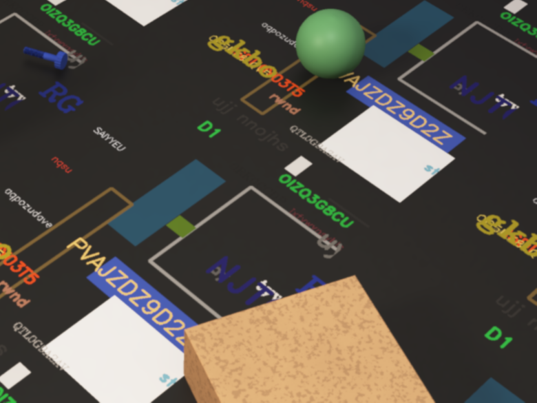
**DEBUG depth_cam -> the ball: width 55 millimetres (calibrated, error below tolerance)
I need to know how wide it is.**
55 millimetres

